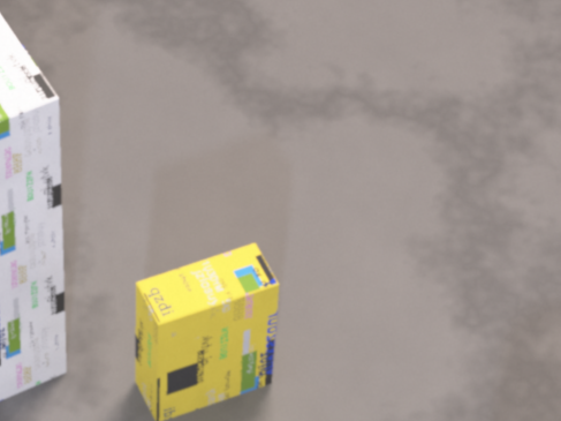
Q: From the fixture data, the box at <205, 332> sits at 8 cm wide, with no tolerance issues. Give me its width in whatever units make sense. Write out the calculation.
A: Real span ≈ 8.0 cm (as stated)
No estimate is needed, so the answer is 8.0 cm.
